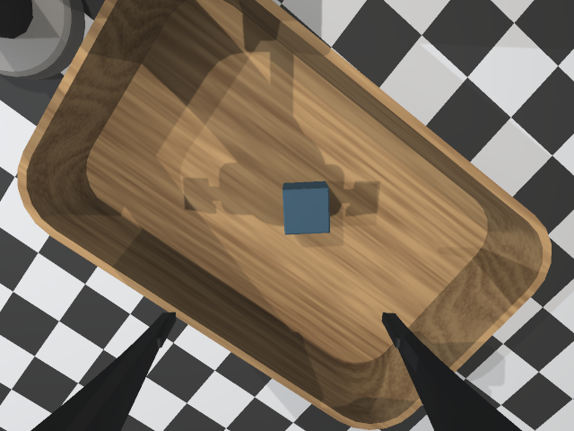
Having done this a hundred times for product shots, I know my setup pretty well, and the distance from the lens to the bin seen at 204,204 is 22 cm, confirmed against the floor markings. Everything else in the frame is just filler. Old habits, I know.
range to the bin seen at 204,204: 22 cm.
